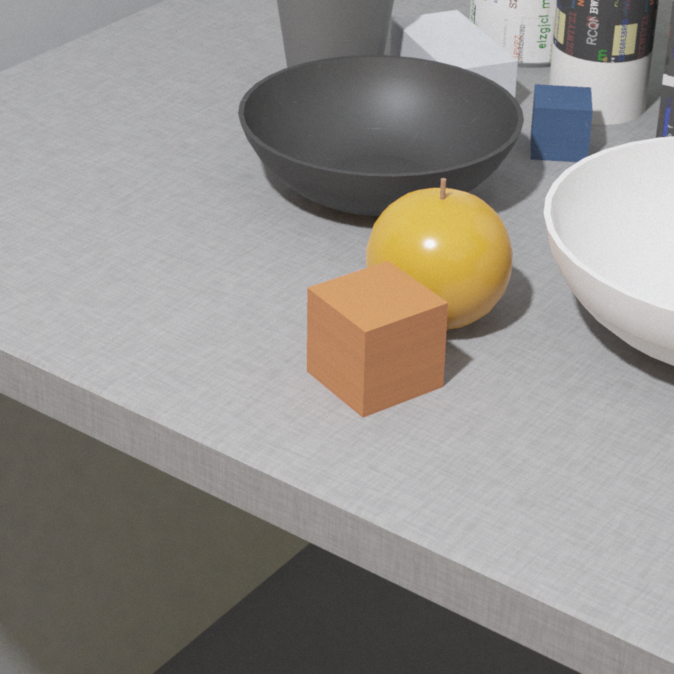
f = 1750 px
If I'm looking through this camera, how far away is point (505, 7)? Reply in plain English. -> The depth of point (505, 7) is 110.3 cm.
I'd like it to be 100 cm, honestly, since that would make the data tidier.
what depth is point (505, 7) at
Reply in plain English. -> The depth of point (505, 7) is 110.3 cm.
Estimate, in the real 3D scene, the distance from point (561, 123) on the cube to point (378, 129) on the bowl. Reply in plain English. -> The distance from point (561, 123) on the cube to point (378, 129) on the bowl is 10.6 cm.
